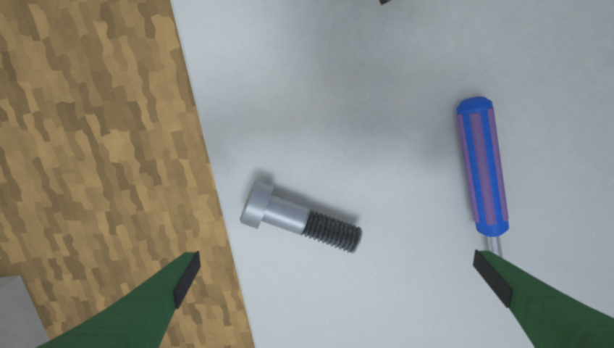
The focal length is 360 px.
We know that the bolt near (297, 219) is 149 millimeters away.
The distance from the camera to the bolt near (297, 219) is 149 millimeters.
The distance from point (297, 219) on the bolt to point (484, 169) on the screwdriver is 77 millimeters.
